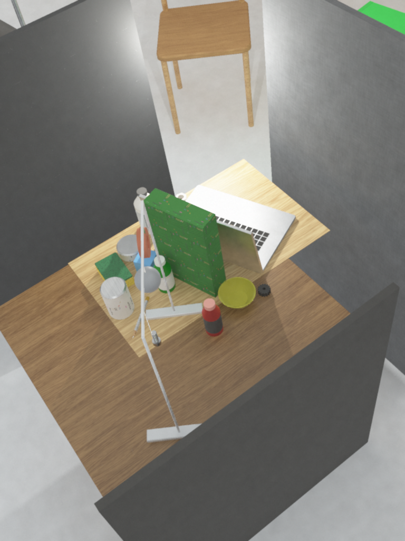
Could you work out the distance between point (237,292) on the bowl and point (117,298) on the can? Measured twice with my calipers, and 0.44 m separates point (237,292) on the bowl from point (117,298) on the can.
0.44 m

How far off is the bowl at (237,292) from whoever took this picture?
2.3 m

